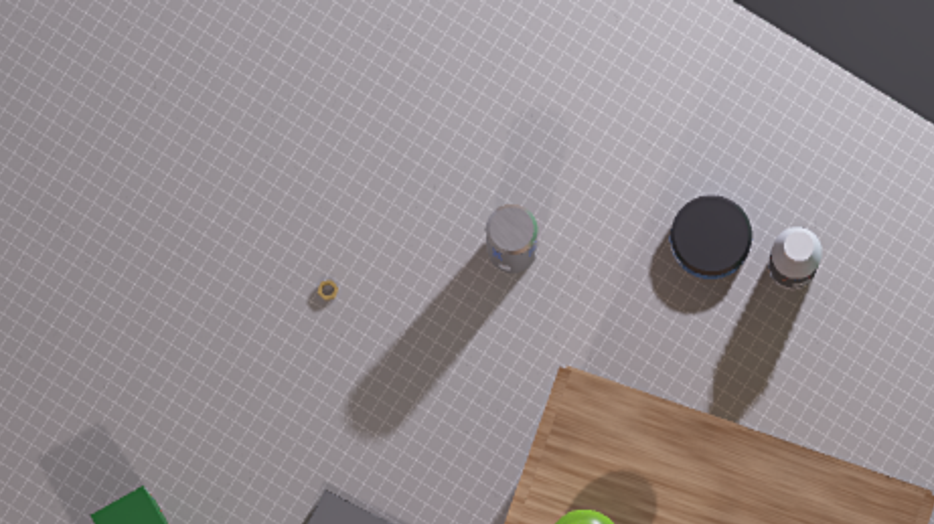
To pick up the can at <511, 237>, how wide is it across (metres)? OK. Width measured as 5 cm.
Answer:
It's 0.05 m.
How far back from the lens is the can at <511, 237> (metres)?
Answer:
That's 4.88 m.
